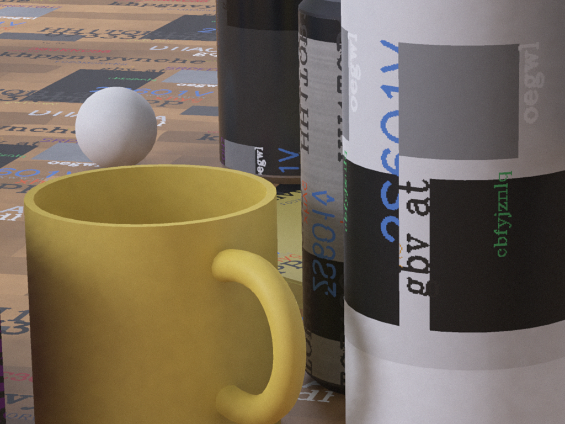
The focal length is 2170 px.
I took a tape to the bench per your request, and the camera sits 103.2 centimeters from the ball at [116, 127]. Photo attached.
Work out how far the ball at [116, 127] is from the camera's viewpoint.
It's 103.2 centimeters away.
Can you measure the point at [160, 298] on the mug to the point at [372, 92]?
9.3 centimeters
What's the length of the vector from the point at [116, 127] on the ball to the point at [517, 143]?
43.8 centimeters
